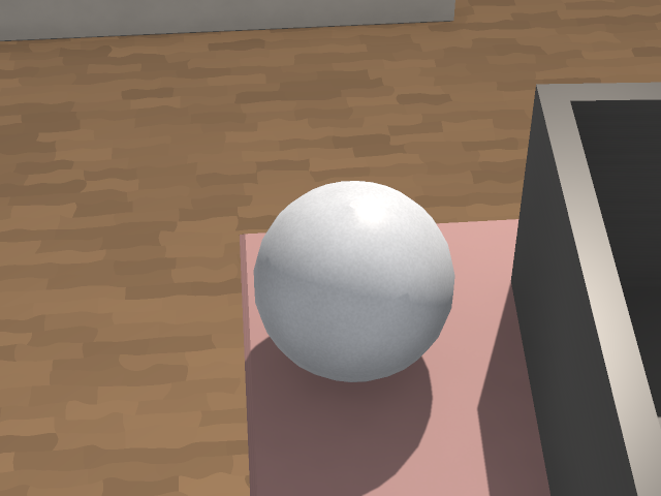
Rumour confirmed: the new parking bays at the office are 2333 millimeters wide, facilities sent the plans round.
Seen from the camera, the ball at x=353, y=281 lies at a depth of 335 millimeters.
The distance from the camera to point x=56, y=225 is 1620 millimeters.
